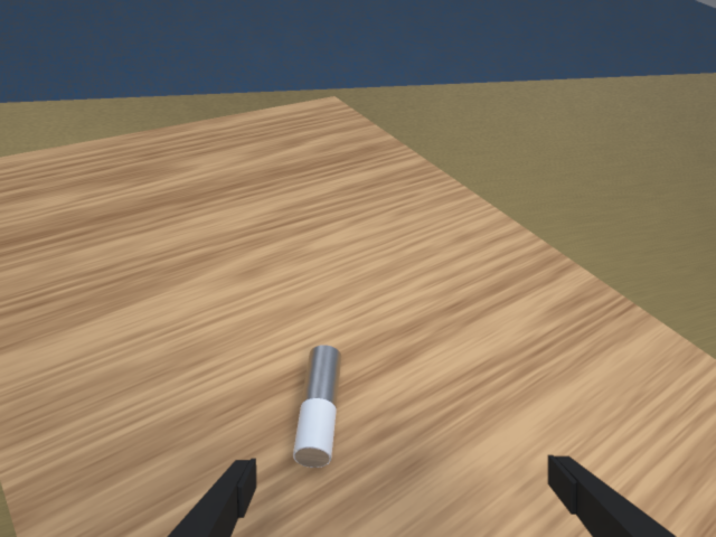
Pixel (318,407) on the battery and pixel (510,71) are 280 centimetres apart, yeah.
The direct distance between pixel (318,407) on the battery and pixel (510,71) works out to 280 centimetres.
